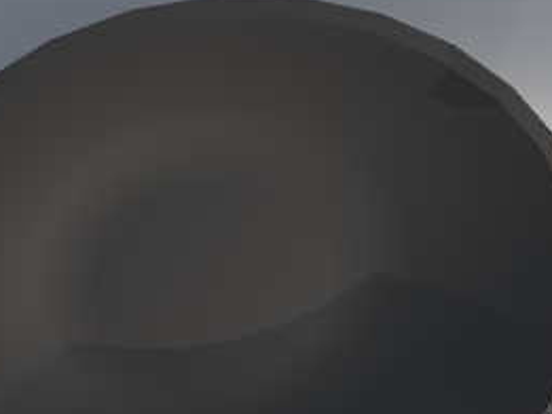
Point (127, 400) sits 183 millimeters from the camera.
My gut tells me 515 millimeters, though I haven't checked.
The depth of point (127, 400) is 183 millimeters.
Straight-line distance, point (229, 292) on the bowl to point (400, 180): 52 millimeters.
